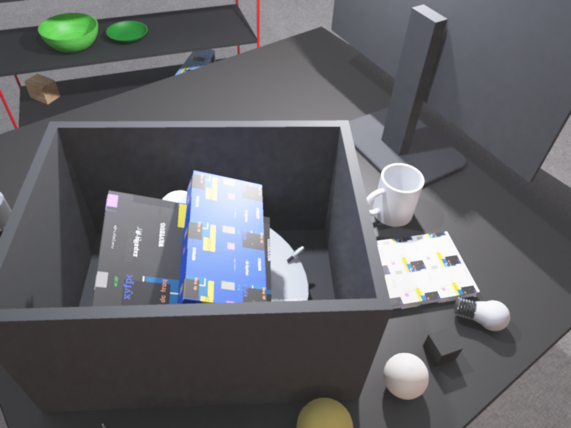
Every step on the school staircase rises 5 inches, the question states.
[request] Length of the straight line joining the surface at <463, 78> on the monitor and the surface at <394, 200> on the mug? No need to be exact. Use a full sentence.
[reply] In the real scene, the surface at <463, 78> on the monitor and the surface at <394, 200> on the mug are separated by 9 inches, point to point.
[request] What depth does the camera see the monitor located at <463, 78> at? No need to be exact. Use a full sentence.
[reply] The distance from the camera to the monitor located at <463, 78> is 31 inches.
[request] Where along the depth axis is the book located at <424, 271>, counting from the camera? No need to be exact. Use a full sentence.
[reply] The distance between the lens and the book located at <424, 271> is 30 inches.
